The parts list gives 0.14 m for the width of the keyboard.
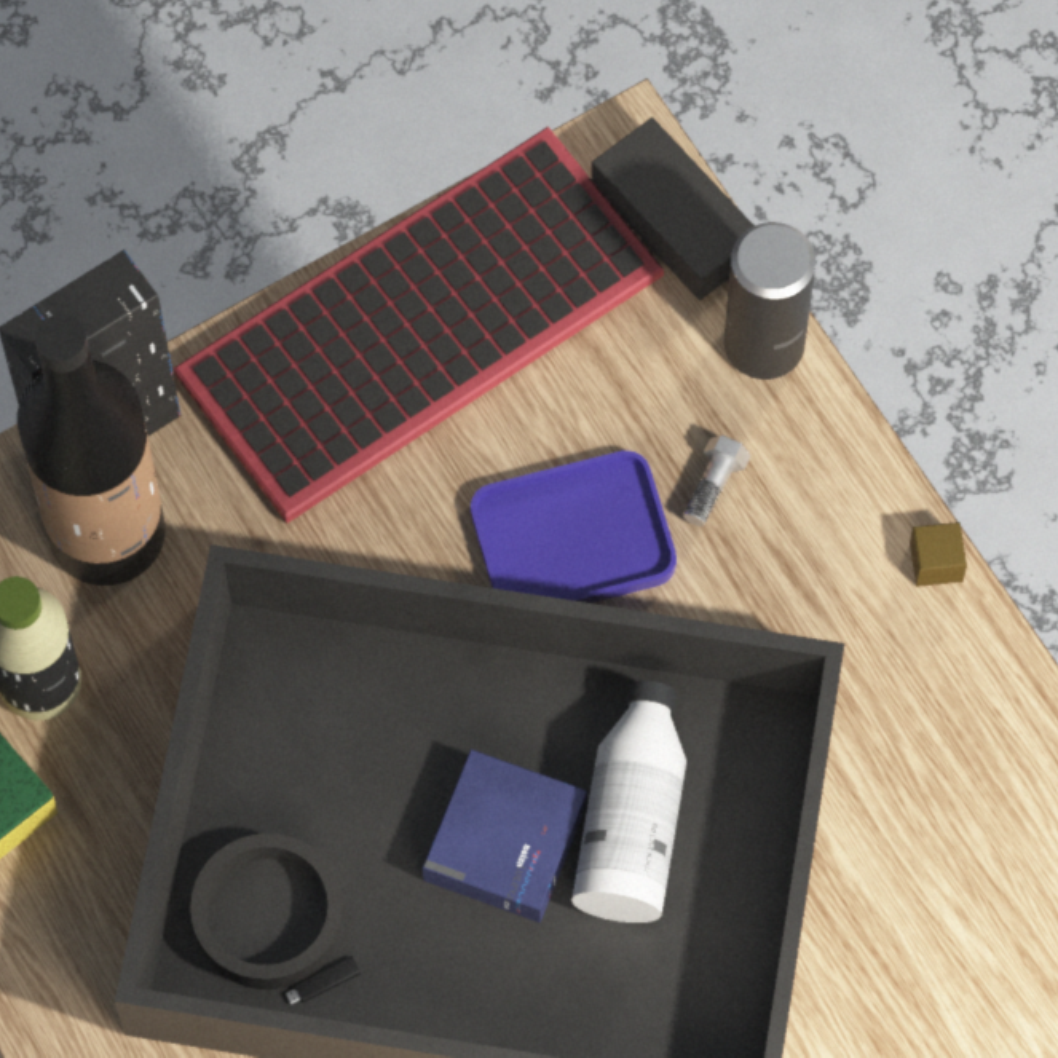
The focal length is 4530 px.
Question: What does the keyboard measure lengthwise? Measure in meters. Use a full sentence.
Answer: The longest visible dimension of the keyboard is 0.32 m.

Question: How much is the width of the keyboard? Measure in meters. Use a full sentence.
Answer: Measured across, the keyboard comes to 0.14 m.

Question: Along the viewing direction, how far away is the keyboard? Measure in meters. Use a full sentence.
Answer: Relative to the camera, the keyboard sits at a depth of 3.16 m.

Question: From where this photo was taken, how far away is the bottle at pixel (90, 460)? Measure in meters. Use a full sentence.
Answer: The z-distance from the camera to the bottle at pixel (90, 460) is 2.92 m.

